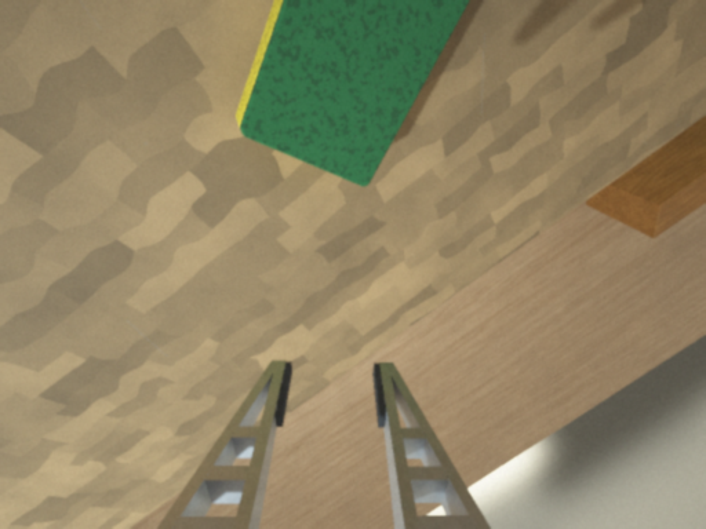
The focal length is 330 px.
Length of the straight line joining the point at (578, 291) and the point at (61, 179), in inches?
87 inches.

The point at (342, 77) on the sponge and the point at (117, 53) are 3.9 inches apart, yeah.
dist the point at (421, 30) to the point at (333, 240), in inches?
5.4 inches.

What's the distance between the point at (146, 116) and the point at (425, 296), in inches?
10.2 inches.

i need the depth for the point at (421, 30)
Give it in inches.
6.1 inches.

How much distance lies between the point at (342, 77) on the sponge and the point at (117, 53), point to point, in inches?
3.9 inches.

